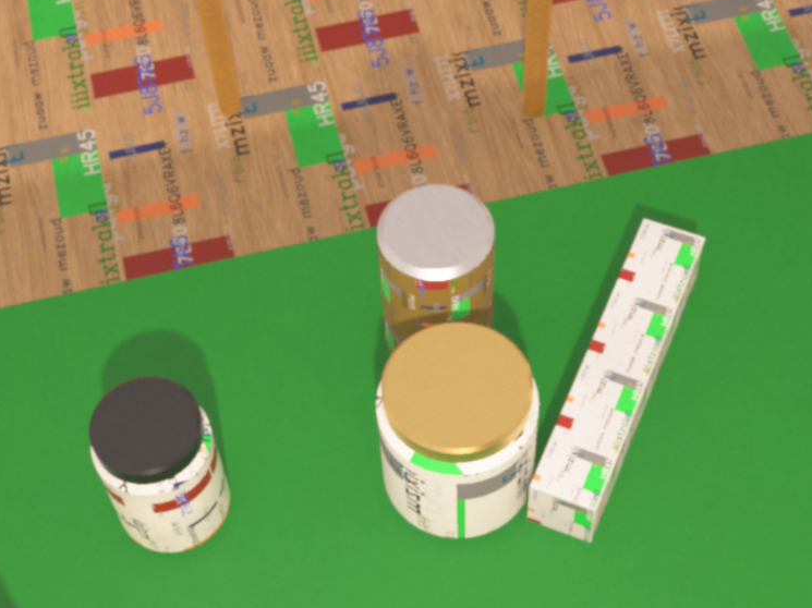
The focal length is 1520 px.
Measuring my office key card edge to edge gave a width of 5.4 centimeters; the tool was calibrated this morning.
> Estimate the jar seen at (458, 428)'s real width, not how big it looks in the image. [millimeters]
~85 mm
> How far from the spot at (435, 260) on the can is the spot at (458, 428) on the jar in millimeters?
~99 mm
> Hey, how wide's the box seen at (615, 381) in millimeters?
~42 mm
